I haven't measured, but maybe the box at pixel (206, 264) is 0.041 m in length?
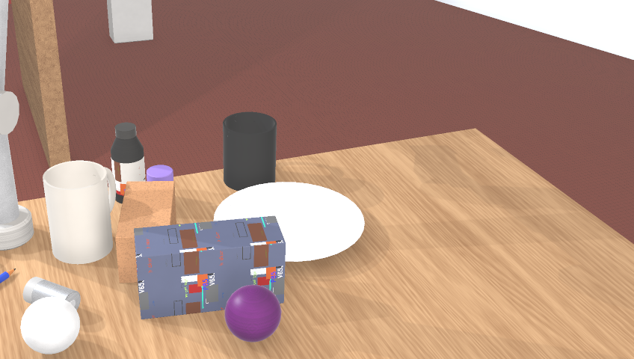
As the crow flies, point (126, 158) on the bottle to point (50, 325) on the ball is 0.35 m.
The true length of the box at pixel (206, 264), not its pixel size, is 0.178 m.
